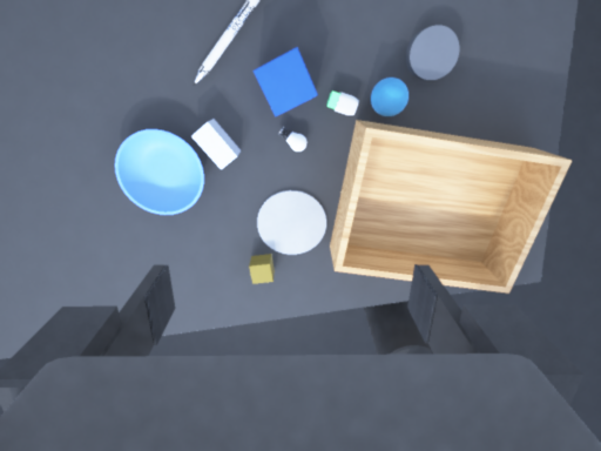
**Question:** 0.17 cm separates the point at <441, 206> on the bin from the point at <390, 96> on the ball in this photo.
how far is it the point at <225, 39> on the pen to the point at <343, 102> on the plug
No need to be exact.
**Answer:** about 0.14 m

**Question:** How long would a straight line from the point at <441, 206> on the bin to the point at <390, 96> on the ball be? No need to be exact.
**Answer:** That 0.17 cm doesn't fit this picture. I'd estimate 0.17 m.

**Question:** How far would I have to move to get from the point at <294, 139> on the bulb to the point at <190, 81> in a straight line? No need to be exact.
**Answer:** about 0.13 m

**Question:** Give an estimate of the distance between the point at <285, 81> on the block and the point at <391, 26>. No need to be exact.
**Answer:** about 0.13 m

